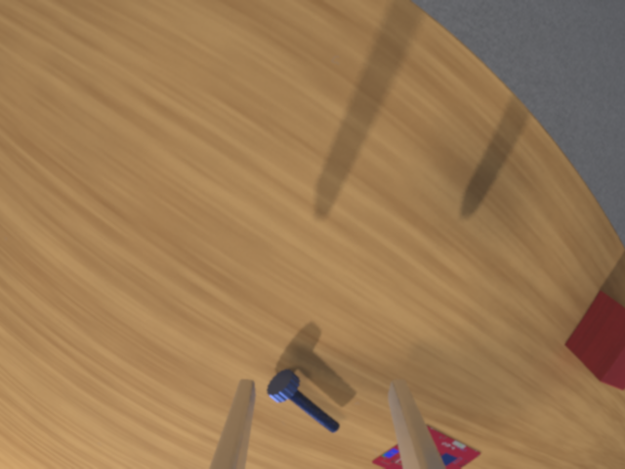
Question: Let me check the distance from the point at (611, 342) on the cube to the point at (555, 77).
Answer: Estimated: 1273 millimeters.

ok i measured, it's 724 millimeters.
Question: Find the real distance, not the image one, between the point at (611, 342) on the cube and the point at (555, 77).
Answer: I get 724 millimeters.

